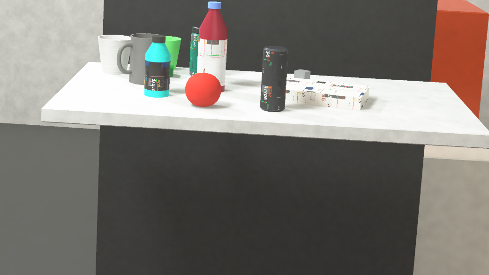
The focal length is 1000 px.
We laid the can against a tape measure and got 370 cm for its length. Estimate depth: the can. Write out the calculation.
370 cm can't be right, so I'll go by the picture.
Physical size ≈ 13.9 cm
Opposite edges: (272, 111), (276, 46)
Apparent size = √((276 − 272)² + (111 − 46)²) = 65 px
Depth = focal length × physical size ÷ apparent size = 1000 × 13.9 ÷ 65 = 213.8 cm
